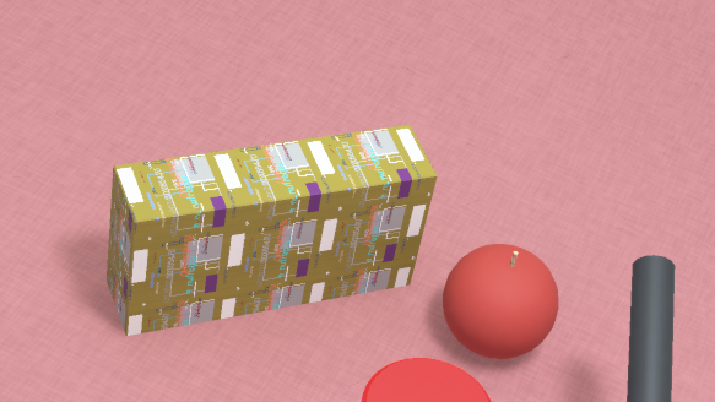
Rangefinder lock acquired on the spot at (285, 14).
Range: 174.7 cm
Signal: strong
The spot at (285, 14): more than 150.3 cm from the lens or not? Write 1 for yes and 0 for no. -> 1
